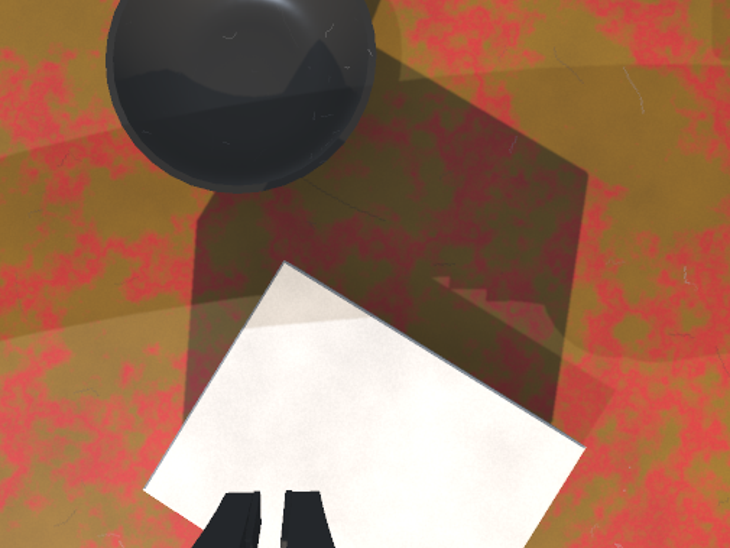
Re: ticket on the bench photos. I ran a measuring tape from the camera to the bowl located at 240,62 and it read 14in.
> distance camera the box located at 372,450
About 11.5in
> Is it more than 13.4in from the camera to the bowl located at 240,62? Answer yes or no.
Yes
